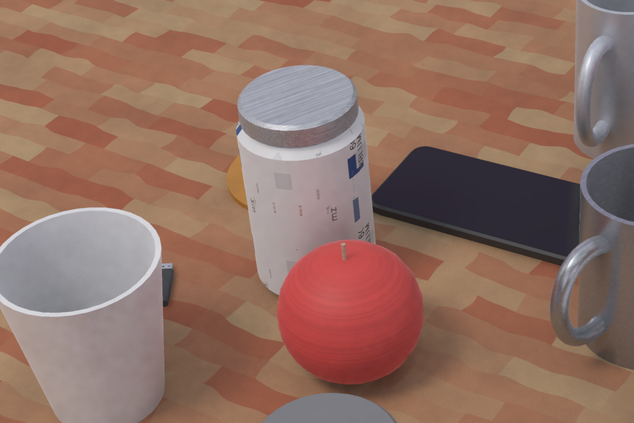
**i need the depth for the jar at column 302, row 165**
76.8 cm

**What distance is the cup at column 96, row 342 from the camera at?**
71.1 cm

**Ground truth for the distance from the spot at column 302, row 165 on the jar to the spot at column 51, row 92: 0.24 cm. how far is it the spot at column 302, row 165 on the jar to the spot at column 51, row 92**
That 0.24 cm doesn't fit this picture. I'd estimate 36.1 cm.

